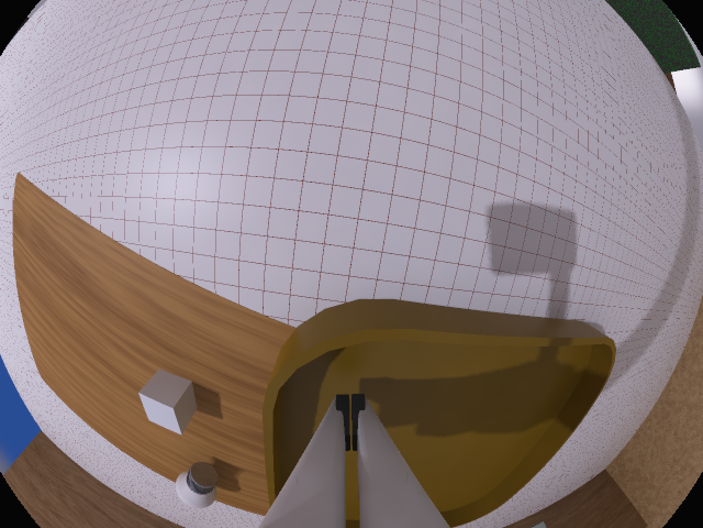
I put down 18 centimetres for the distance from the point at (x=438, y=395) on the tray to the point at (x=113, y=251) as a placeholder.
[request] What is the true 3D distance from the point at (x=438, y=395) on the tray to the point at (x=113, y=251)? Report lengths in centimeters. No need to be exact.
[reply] ~22 centimetres
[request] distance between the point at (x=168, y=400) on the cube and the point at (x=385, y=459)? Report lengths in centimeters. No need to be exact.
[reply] ~12 centimetres
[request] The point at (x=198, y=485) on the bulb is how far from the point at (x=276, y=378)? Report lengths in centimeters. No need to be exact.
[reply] ~16 centimetres
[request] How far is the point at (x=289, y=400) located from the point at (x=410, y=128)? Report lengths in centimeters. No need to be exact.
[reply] ~16 centimetres
